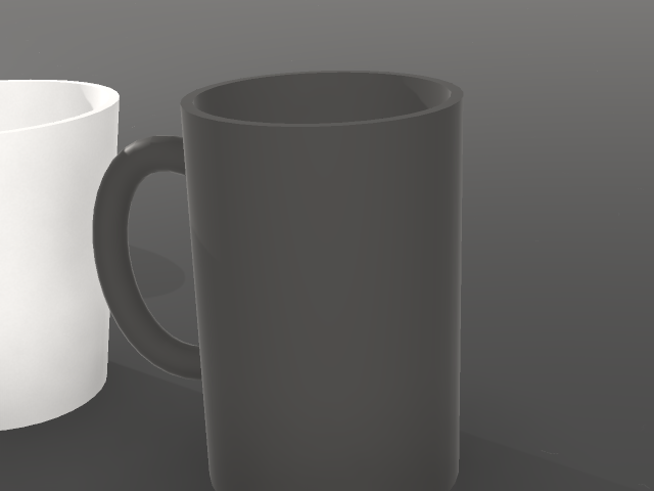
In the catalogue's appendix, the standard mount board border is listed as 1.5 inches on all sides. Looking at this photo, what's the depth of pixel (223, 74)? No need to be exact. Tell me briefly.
35 inches or so.
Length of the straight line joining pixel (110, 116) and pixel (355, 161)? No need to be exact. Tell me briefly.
Somewhere around 4 inches.
